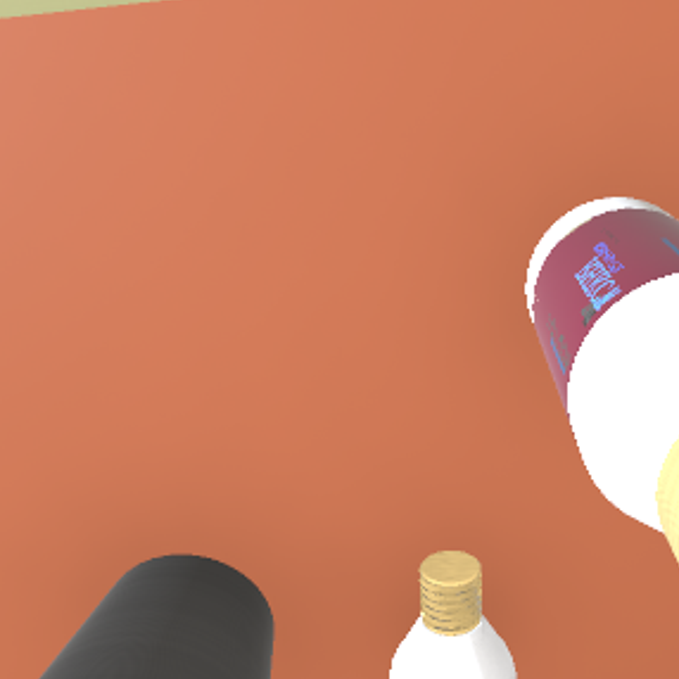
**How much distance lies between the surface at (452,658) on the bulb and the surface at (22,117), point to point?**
6.7 inches

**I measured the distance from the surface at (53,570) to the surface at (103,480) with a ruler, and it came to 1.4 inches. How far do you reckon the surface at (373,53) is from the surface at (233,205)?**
Straight line: 2 inches.

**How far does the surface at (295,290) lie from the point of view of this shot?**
It's 9.2 inches away.

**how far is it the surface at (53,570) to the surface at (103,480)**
It's 1.4 inches.

